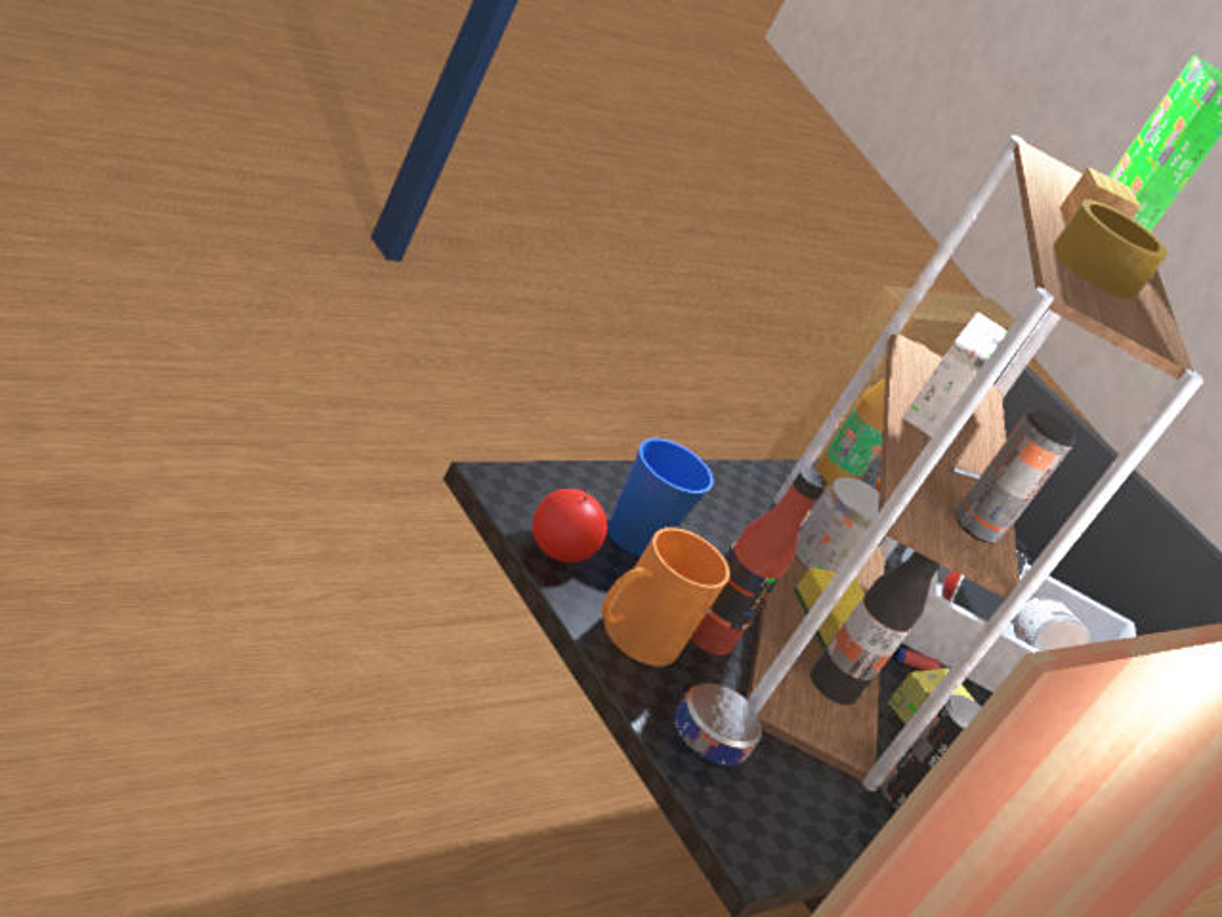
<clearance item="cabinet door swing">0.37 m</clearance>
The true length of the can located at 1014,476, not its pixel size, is 0.14 m.
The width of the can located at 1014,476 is 0.05 m.
